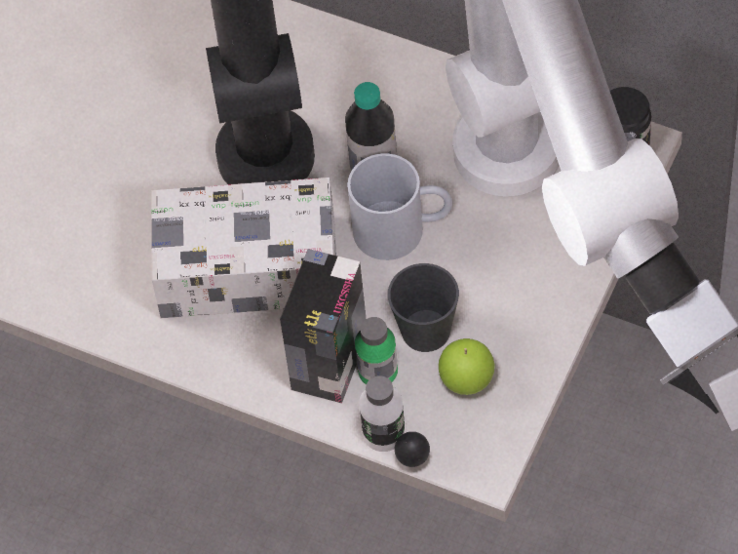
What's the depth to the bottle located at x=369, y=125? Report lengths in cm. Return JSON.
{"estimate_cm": 308}
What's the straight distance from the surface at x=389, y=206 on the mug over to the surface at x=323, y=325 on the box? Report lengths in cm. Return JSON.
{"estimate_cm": 31}
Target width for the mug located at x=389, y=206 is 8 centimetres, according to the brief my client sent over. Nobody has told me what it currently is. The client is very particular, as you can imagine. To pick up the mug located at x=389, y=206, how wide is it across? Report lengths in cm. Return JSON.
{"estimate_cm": 11}
